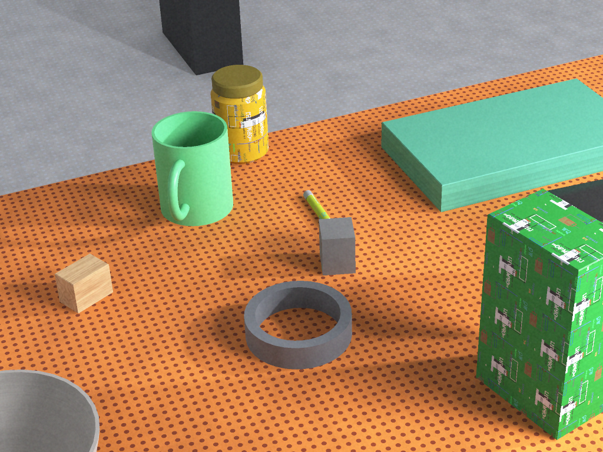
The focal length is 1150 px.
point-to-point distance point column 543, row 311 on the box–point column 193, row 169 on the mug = 17 in
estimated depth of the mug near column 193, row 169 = 45 in
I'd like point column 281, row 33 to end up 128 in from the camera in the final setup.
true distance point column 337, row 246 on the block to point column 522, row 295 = 10 in
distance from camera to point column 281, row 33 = 122 in
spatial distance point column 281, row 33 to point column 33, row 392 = 90 in
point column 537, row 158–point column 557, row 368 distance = 15 in
